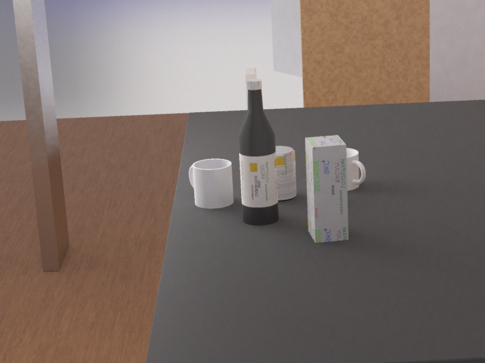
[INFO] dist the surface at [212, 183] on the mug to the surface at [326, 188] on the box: 0.34 meters.
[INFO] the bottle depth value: 2.36 meters.
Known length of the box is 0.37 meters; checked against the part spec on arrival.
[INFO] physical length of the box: 0.37 meters.
